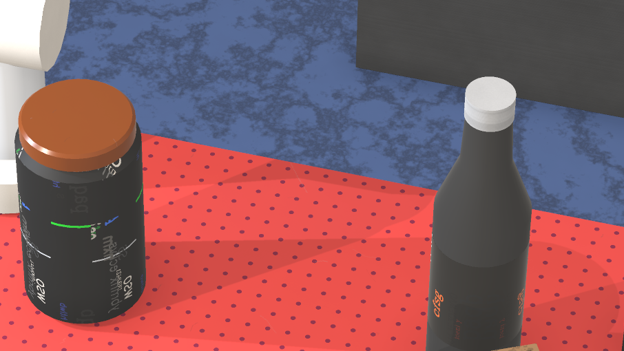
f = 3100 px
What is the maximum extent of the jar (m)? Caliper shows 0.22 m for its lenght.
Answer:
0.22 m.
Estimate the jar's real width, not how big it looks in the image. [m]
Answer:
0.1 m.
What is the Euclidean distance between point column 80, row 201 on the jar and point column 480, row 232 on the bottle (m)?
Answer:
0.34 m.
